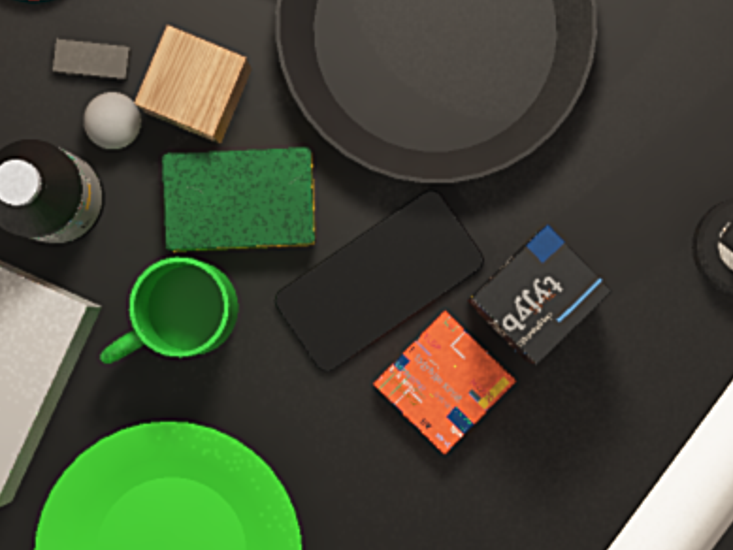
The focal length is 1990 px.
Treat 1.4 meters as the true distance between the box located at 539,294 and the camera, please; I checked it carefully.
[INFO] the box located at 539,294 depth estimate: 1.4 meters
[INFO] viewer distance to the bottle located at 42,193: 1.4 meters
